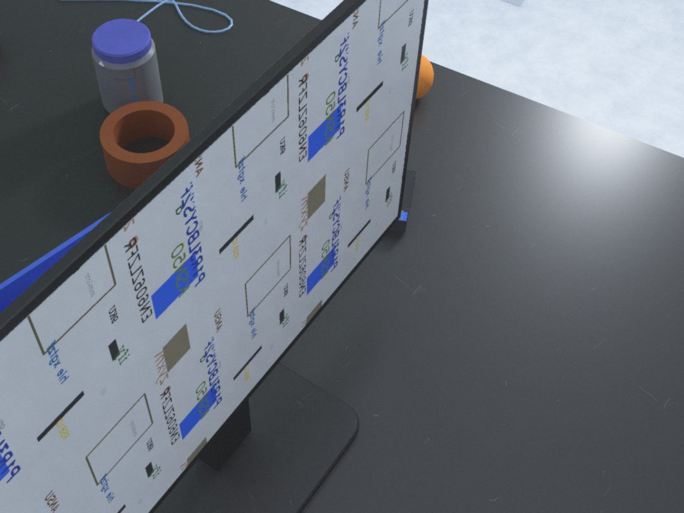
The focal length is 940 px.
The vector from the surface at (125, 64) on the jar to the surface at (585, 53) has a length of 70.3 inches.
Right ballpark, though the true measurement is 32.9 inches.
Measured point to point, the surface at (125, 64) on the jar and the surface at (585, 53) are 32.9 inches apart.
